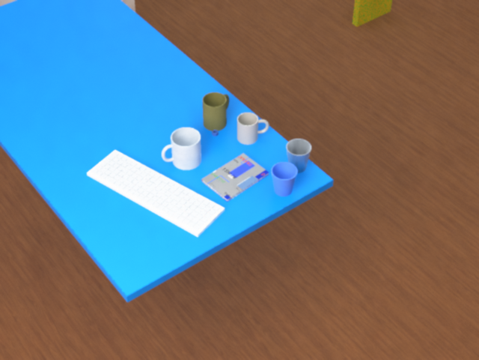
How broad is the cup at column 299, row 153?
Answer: Just about 0.07 m.
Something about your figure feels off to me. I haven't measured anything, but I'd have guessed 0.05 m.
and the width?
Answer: Somewhere near 0.07 m.
